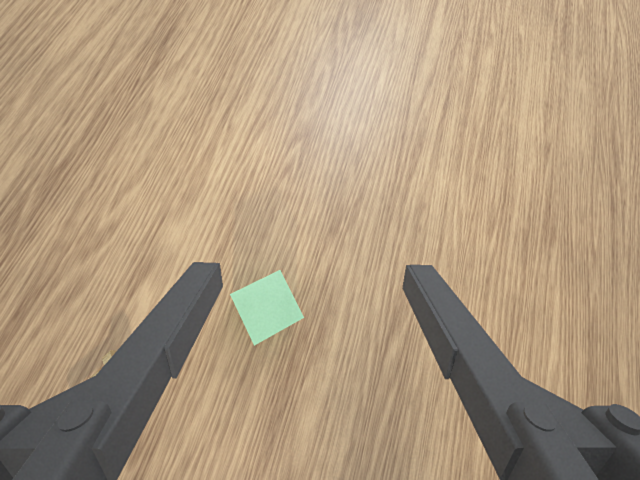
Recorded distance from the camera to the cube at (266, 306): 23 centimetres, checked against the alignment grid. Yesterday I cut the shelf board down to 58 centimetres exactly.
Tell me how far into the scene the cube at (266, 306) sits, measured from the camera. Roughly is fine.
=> The range from the camera to the cube at (266, 306) is 23 centimetres.
